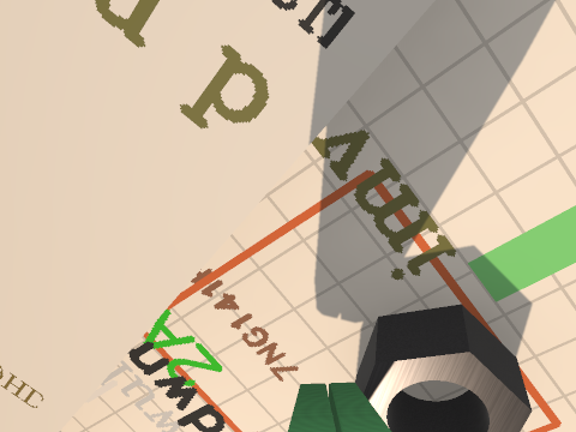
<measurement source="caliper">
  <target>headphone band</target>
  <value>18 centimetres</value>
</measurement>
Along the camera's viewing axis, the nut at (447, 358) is 11 centimetres out.
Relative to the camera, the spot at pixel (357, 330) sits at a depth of 13 centimetres.
